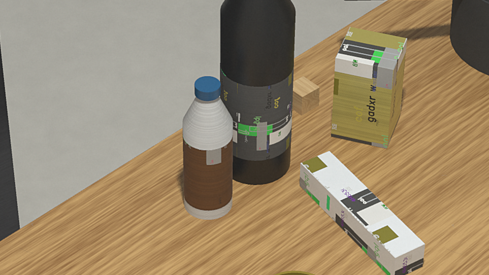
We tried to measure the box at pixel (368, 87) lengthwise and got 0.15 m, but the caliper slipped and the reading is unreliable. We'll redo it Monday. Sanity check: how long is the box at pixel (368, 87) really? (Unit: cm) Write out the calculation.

Depth ≈ 204.7 cm
Edge pixels: (362, 143), (372, 31)
Apparent span = √((372 - 362)² + (143 - 31)²) = 112 px
Focal length ≈ 1630 px
Physical span = depth · apparent span / focal length = 204.7 · 112 / 1630 = 14.1 cm
